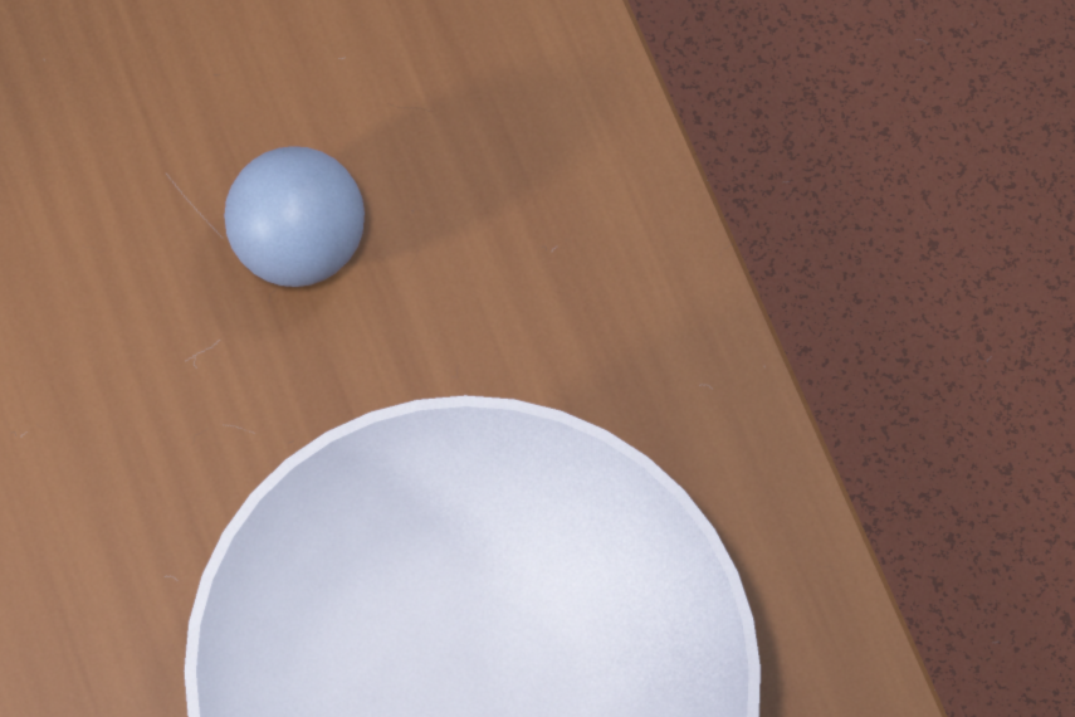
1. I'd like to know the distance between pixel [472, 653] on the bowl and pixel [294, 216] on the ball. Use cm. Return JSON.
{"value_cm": 13}
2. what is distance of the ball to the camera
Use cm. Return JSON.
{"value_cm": 91}
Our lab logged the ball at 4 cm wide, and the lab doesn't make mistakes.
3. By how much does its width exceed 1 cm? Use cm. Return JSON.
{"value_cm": 3}
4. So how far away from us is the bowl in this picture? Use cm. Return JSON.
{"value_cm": 93}
